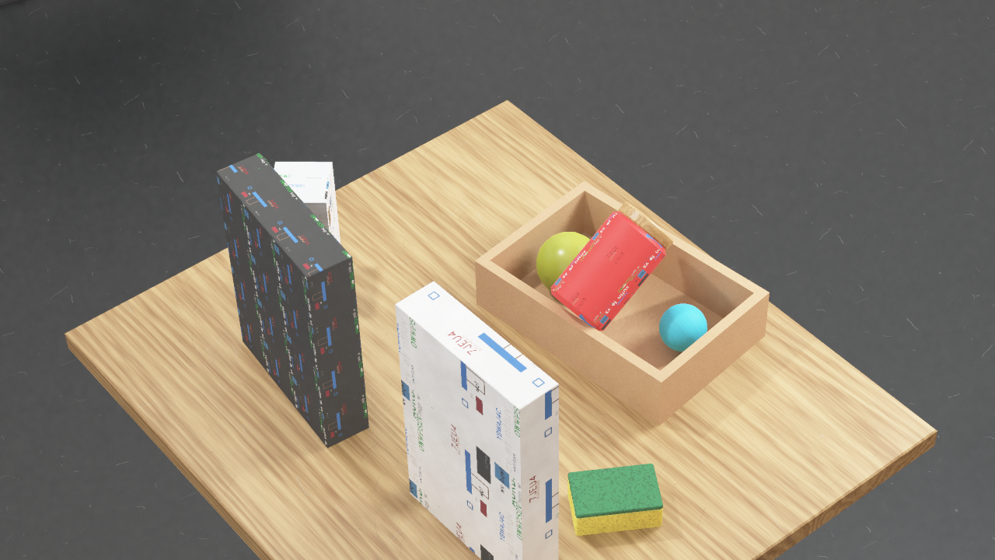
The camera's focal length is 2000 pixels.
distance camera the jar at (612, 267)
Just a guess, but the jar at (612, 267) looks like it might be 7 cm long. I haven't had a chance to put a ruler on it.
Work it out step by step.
True size ≈ 14.1 cm
Edges: (573, 313), (650, 220)
Size in pixels = sqrt((650 - 573)^2 + (313 - 220)^2) = 121 px
Distance = focal length * true size / size in pixels = 2000 * 14.1 / 121 = 233.1 cm
